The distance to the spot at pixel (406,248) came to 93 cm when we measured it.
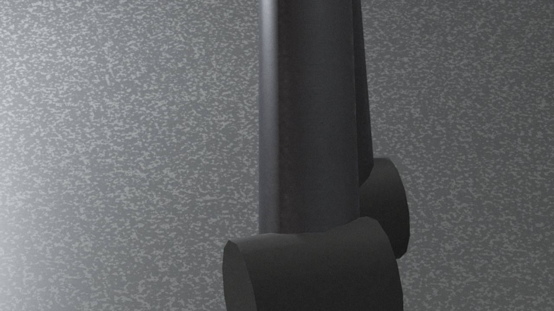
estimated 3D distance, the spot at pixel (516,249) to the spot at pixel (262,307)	47.6 cm.
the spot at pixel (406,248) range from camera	93 cm.
